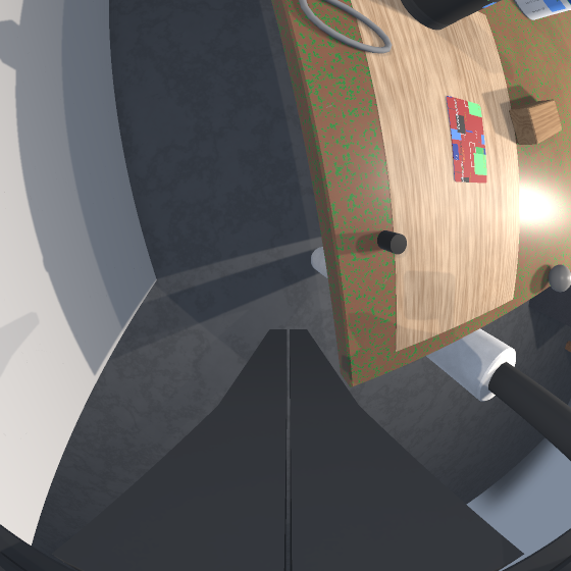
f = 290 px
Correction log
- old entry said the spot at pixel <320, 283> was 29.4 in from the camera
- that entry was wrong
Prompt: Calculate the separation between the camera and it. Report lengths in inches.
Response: Roughly 40.7 in from the viewpoint.

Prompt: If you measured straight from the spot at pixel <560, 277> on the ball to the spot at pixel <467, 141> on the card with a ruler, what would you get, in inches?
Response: Just about 10.9 in.

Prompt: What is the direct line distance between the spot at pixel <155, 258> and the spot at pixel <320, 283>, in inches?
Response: roughly 23.1 in

